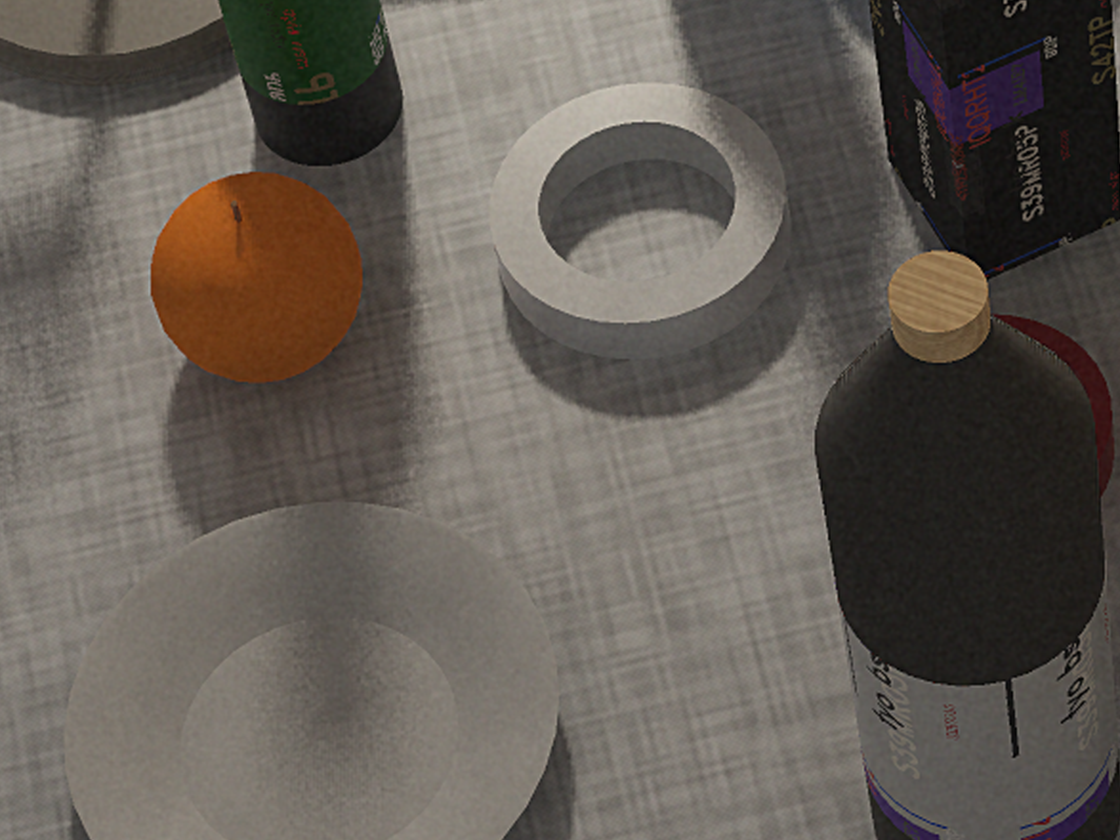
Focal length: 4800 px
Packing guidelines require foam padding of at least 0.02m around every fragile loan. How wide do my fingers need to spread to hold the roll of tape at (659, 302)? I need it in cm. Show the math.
Distance ≈ 182.4 cm
Edge pixels: (497, 257), (785, 184)
Size in the image = √((785 − 497)² + (257 − 184)²) = 297 px
Actual size = distance × size in the image ÷ focal length = 182.4 × 297 ÷ 4800 = 11.3 cm
